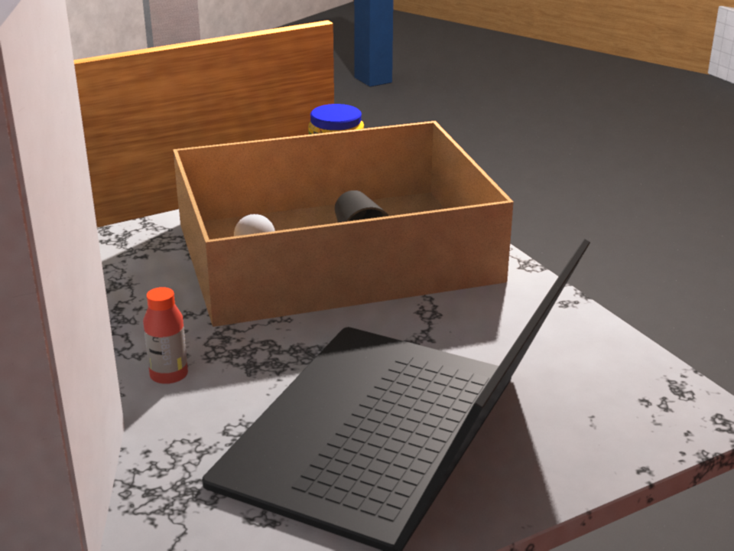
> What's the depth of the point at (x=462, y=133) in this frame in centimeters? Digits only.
372.3
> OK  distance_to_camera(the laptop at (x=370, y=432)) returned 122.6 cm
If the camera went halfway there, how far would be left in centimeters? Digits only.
61.3
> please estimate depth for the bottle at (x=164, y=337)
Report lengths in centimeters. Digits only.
130
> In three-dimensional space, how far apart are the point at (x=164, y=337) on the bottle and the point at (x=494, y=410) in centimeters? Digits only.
41.2
